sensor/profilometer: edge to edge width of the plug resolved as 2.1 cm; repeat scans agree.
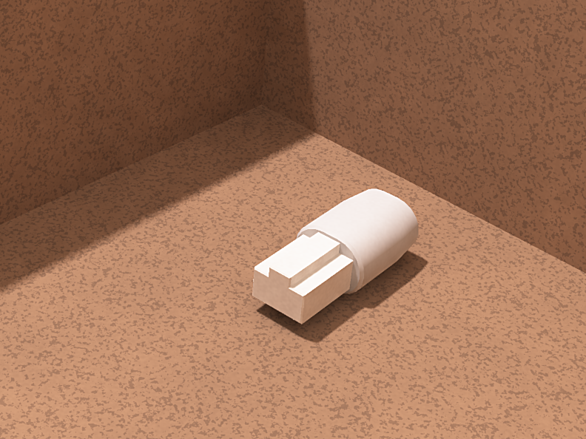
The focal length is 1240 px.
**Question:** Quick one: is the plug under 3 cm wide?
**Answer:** yes

